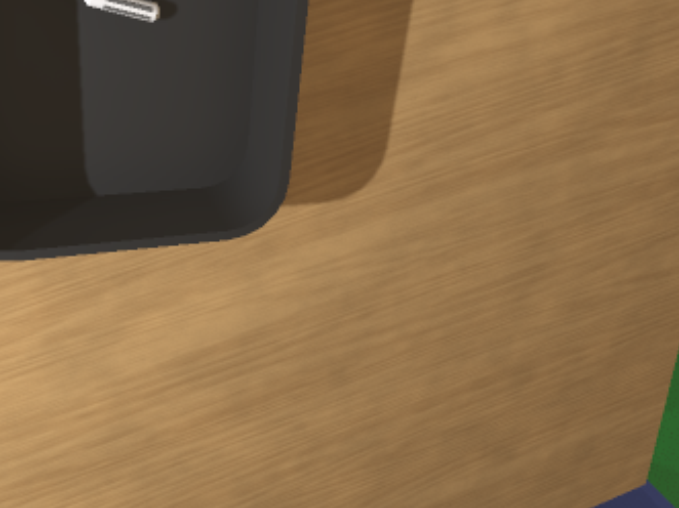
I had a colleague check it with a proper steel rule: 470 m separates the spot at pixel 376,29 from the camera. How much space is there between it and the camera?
Roughly 470 mm. The 470 m figure must have the wrong number or unit.
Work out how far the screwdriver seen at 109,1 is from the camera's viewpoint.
~379 mm
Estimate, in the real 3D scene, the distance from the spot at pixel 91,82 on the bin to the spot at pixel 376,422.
~406 mm
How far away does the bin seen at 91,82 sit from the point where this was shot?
~407 mm
